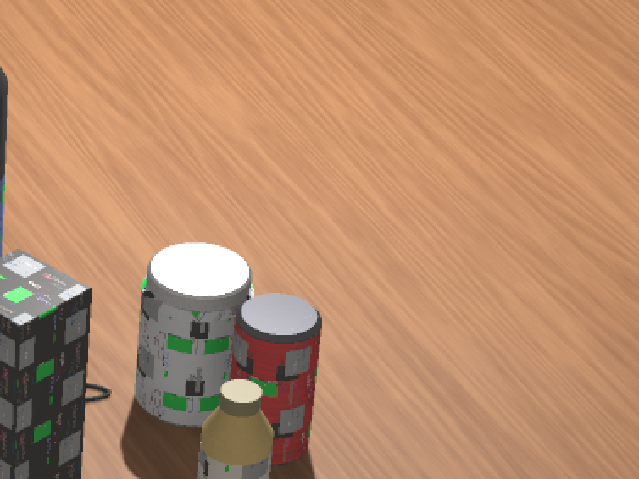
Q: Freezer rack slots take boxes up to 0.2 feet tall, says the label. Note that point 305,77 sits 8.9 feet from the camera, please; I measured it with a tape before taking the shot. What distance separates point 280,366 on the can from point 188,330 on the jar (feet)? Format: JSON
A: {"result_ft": 0.3}
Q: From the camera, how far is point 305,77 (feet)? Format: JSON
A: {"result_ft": 8.9}
